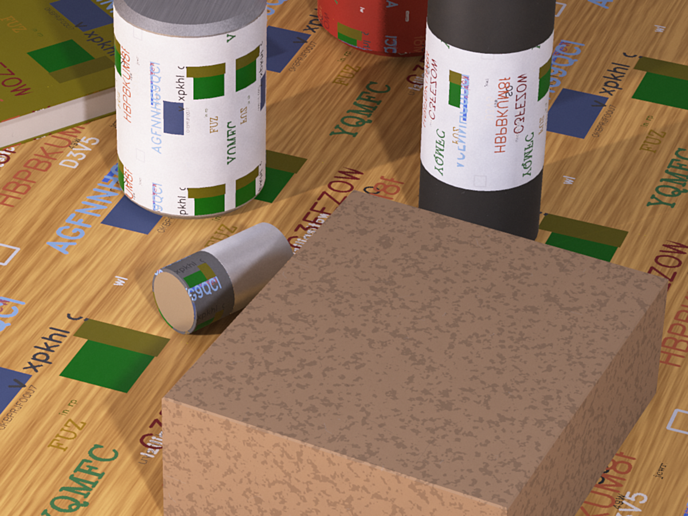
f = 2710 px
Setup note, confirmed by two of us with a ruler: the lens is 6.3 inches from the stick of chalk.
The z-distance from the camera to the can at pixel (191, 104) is 51 inches.
